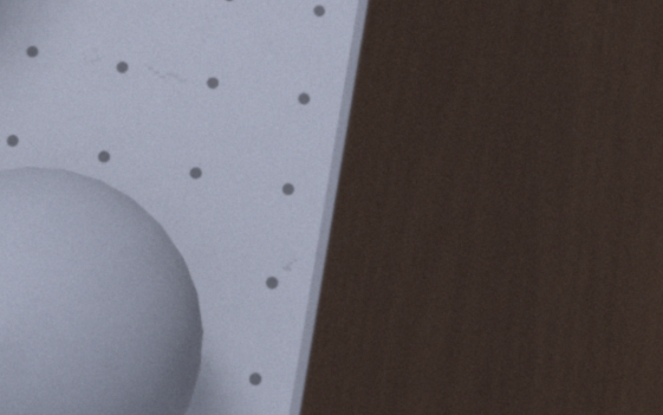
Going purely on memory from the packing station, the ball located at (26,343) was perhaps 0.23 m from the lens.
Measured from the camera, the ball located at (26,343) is 0.167 m away.
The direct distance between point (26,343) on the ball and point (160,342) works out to 0.021 m.
